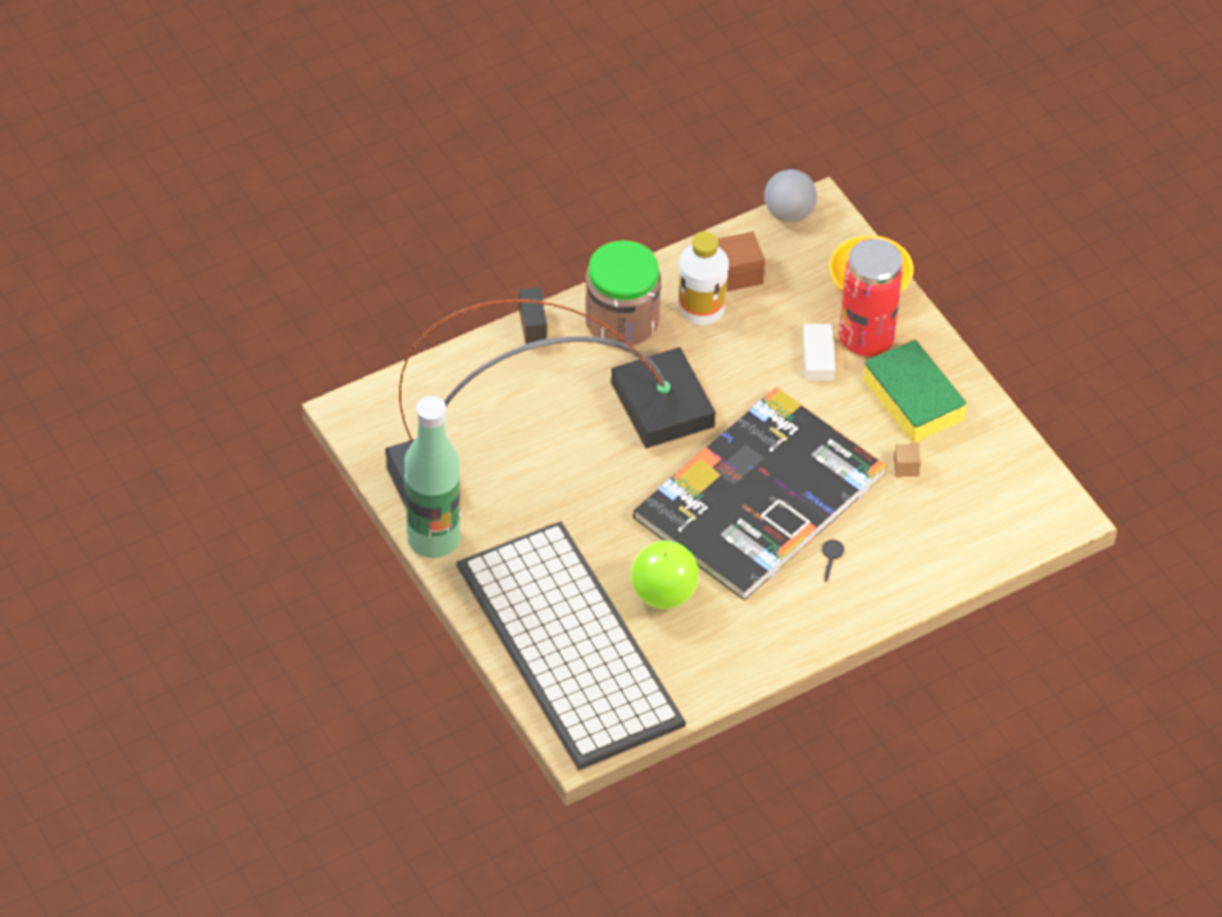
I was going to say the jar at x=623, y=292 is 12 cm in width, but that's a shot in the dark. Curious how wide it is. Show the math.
Distance ~ 465.4 cm
Edge pixels: (585, 293), (660, 293)
Apparent size = 660 - 585 = 75 px
Focal length ~ 4070 px
True size = distance * apparent size / focal length = 465.4 * 75 / 4070 = 8.6 cm
